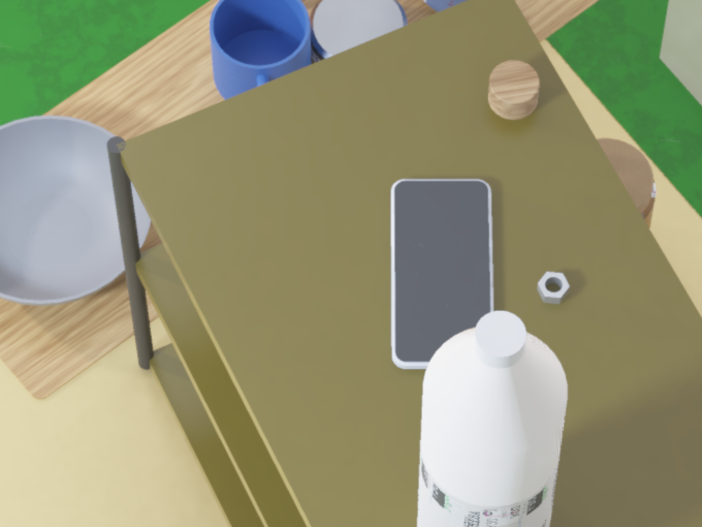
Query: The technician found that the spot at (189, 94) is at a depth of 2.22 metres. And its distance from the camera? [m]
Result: 2.22 metres
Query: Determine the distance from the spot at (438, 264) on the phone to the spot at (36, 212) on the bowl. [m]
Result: 0.45 metres
